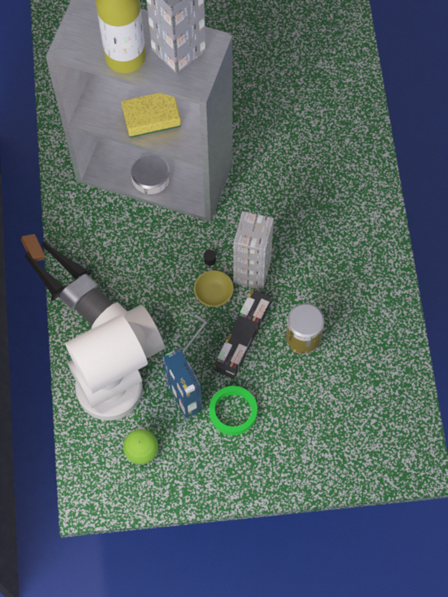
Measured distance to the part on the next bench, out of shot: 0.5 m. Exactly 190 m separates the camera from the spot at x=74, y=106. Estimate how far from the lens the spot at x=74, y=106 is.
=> About 2.64 m, going by the photo. Is 190 m a typo?
